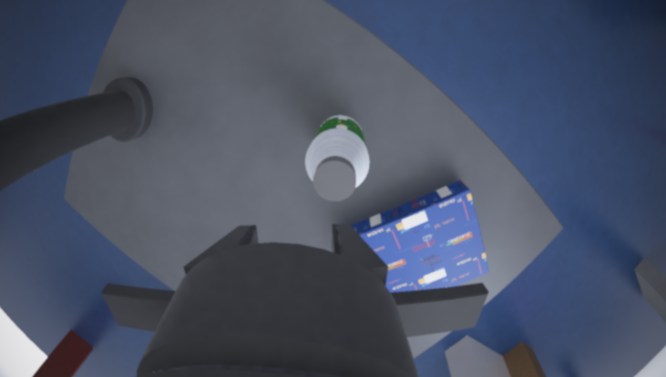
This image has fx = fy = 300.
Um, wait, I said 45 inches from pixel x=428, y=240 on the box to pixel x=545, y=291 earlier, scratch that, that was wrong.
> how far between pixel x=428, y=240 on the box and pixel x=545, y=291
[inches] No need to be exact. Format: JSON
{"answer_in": 60}
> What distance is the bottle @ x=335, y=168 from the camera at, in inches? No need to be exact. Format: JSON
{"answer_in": 8}
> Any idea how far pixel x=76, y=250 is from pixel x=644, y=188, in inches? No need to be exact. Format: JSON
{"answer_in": 137}
